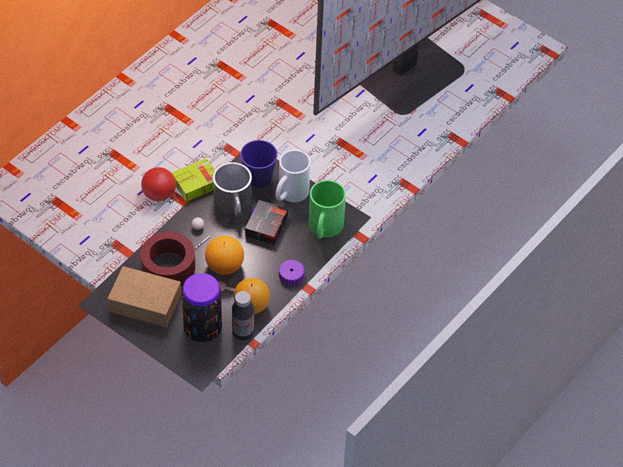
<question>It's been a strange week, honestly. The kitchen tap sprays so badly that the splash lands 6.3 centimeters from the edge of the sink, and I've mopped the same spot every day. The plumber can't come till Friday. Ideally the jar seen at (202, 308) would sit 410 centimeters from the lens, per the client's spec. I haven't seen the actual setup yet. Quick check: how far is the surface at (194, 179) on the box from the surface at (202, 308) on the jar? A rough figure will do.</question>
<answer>42 centimeters</answer>
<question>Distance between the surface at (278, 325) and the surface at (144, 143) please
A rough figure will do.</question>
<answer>57 centimeters</answer>
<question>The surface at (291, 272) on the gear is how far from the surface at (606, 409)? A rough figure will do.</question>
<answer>115 centimeters</answer>
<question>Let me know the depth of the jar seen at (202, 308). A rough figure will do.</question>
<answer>341 centimeters</answer>
